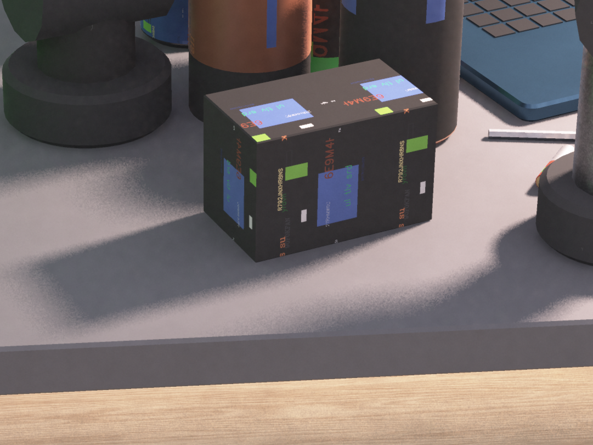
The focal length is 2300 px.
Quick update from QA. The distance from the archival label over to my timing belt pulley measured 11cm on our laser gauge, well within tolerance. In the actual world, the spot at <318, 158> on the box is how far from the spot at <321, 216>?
About 4cm.

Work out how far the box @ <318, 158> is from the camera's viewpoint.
About 126cm.

